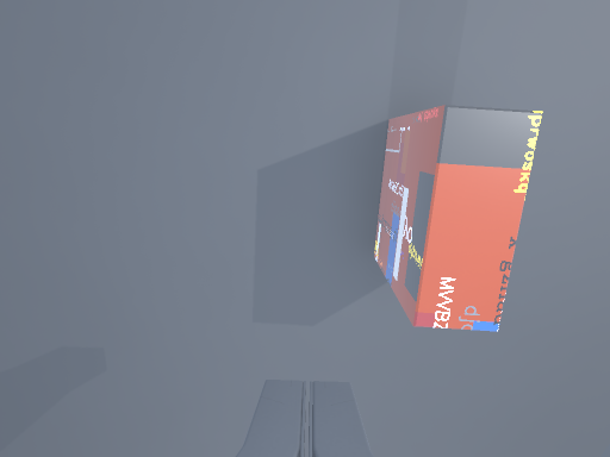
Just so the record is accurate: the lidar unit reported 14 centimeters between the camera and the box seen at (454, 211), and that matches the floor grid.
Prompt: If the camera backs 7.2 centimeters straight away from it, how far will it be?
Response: 21.2 centimeters

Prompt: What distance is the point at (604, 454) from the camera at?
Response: 56.6 centimeters

